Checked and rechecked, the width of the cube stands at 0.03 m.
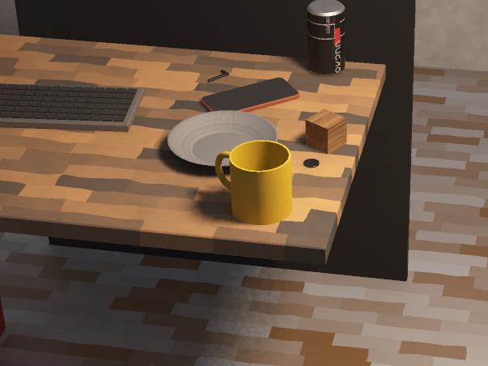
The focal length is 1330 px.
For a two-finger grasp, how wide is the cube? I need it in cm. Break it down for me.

Actual size ≈ 3.0 cm (as stated)
No estimate is needed, so the answer is 3.0 cm.
